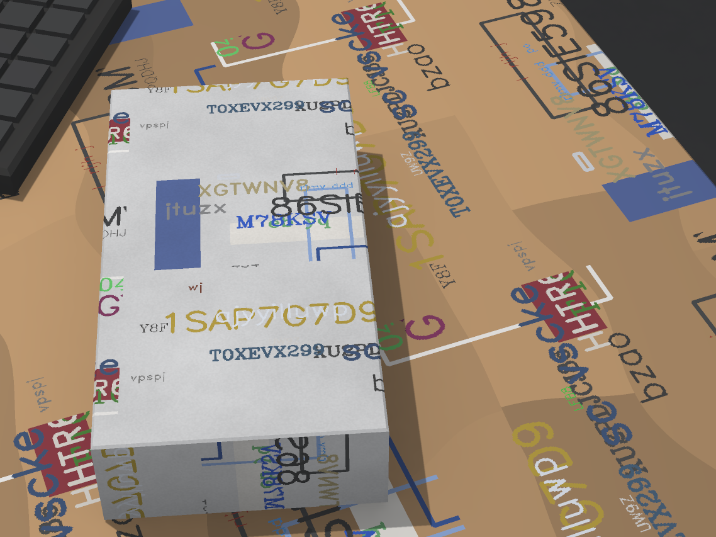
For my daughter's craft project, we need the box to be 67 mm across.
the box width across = 91 mm
